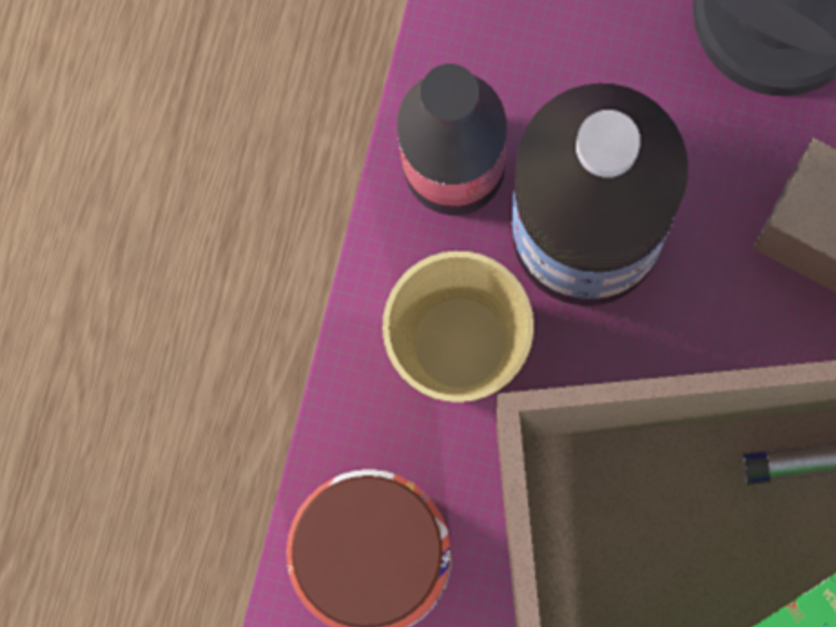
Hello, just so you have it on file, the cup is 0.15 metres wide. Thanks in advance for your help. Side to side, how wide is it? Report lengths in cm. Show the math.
Actual size = 15.0 cm, as given
Answer: 15.0 cm
